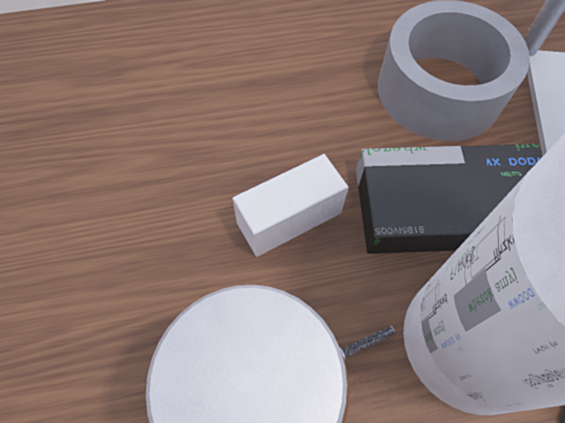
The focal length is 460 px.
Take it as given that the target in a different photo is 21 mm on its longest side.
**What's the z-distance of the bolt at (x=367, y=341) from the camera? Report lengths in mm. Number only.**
287

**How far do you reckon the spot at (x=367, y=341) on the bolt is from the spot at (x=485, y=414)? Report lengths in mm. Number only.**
79

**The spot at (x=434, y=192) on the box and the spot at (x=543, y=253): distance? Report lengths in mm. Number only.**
172

